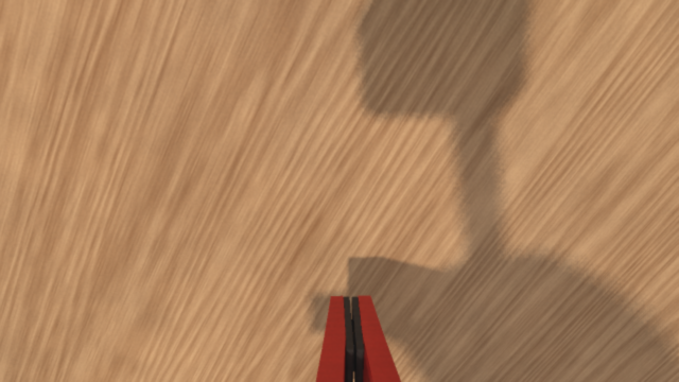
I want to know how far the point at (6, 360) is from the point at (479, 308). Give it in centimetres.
20.1 cm

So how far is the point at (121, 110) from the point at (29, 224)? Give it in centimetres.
5.7 cm

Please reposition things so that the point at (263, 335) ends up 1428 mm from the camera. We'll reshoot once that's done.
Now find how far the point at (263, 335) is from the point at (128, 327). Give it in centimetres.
5.5 cm

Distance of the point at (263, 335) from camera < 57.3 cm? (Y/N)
Y

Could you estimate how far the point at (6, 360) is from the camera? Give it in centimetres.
15.4 cm

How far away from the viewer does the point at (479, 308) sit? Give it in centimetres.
16.2 cm

